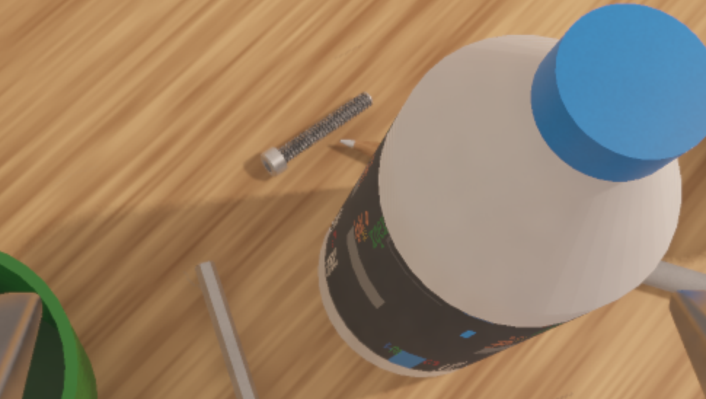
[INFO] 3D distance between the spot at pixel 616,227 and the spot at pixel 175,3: 0.201 m
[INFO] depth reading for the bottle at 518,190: 0.206 m
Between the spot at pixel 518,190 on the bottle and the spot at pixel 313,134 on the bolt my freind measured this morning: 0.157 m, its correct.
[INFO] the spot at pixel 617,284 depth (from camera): 0.239 m
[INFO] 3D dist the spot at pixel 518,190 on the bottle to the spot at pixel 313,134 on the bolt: 0.157 m
